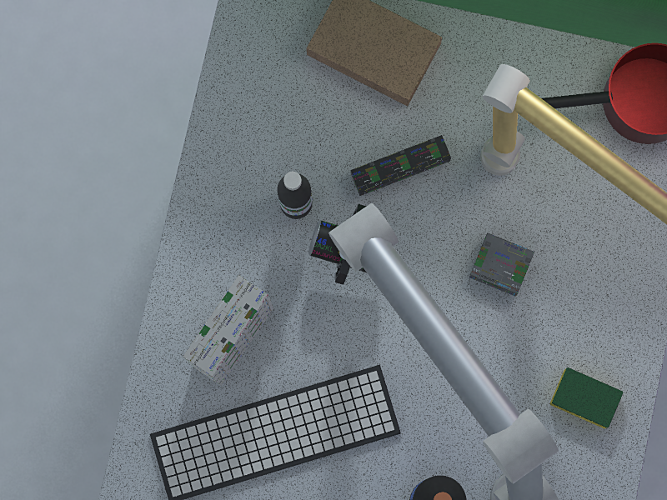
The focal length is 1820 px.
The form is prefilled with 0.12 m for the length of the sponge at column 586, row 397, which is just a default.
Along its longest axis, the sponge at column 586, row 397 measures 0.11 m.
